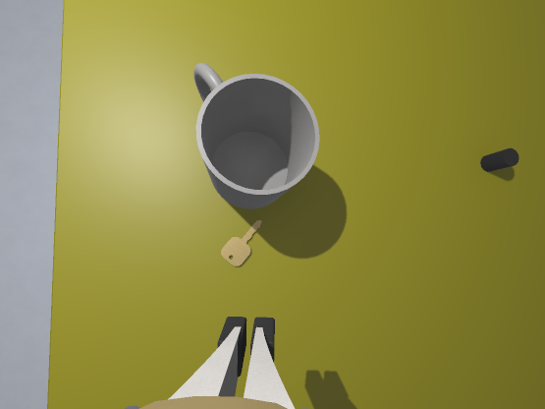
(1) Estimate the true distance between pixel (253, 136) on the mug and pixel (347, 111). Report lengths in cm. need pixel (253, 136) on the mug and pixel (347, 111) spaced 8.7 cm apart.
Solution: 10.5 cm
